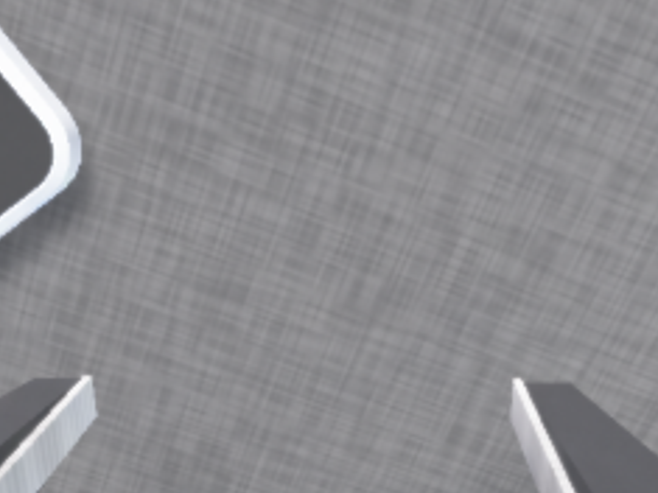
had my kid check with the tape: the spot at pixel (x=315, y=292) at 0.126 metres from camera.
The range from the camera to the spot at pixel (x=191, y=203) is 0.122 metres.
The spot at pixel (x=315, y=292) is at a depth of 0.126 metres.
